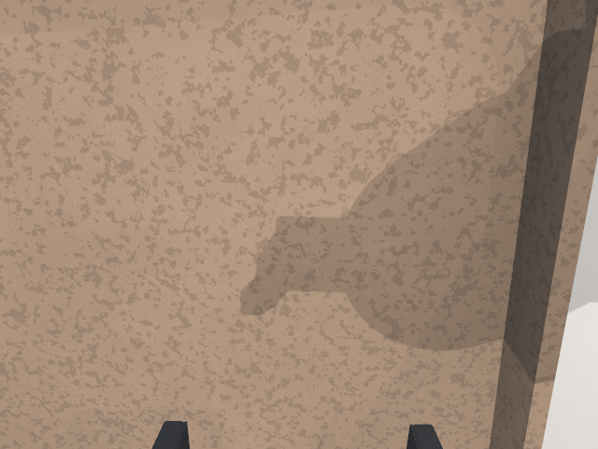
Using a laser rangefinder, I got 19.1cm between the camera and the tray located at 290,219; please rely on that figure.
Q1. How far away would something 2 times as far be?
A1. That comes to 38.2cm.

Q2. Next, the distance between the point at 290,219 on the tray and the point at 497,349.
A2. Straight line: 12.5cm.

